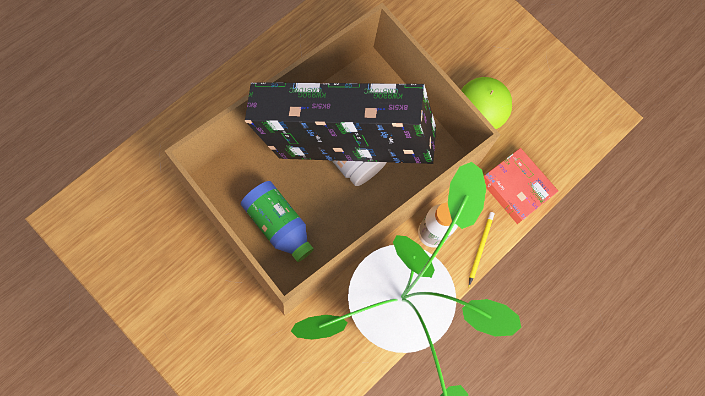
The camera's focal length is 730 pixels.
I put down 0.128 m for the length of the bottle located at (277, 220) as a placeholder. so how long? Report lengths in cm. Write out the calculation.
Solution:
Distance from the camera: about 102.3 cm
Opposite edges: (253, 189), (306, 256)
Apparent size = sqrt((306 - 253)^2 + (256 - 189)^2) = 85 px
True size = distance from the camera * apparent size / focal length = 102.3 * 85 / 730 = 11.9 cm
